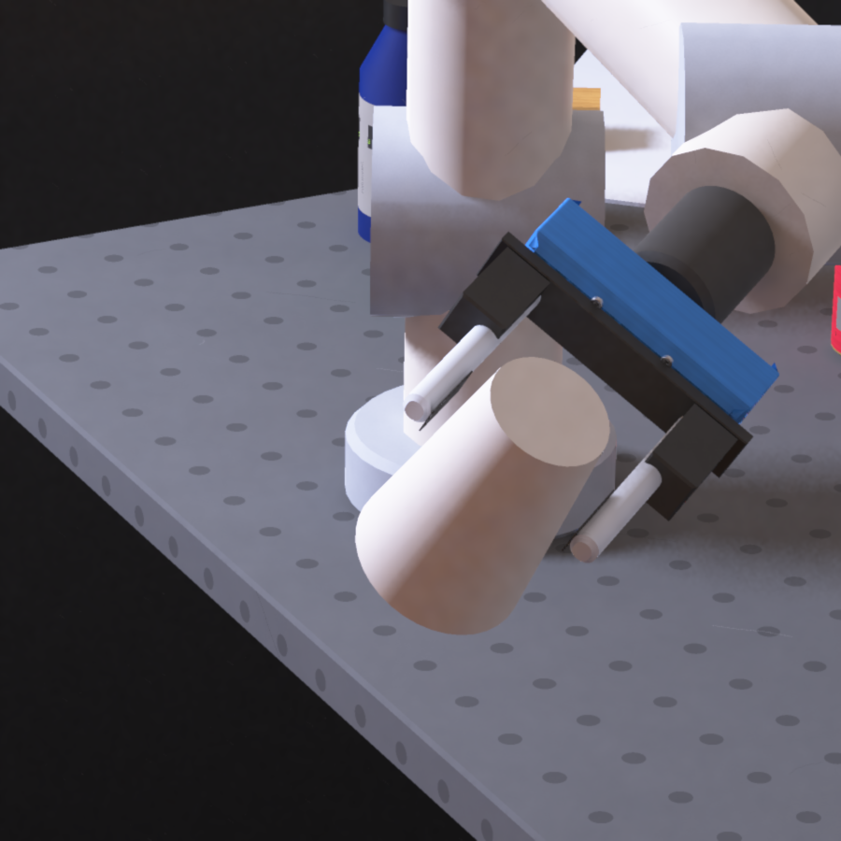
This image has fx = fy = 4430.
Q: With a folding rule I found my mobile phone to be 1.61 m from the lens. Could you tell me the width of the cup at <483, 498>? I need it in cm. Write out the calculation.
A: Depth ≈ 158.3 cm
Edges: (416, 452), (556, 532)
Apparent size = √((556 - 416)² + (532 - 452)²) = 161 px
Real size = depth × apparent size / focal length = 158.3 × 161 / 4430 = 5.8 cm
